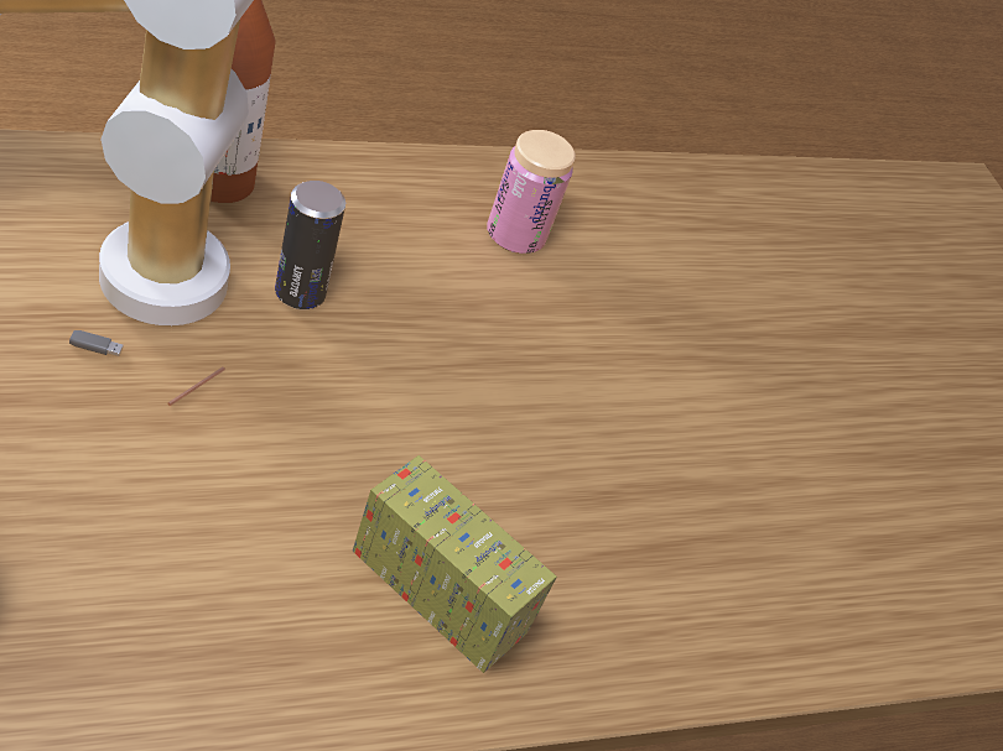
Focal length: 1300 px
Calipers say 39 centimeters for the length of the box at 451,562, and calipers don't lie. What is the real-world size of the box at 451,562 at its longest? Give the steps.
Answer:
Physical span ≈ 39.0 cm (from the question)
So the length is 39.0 cm.
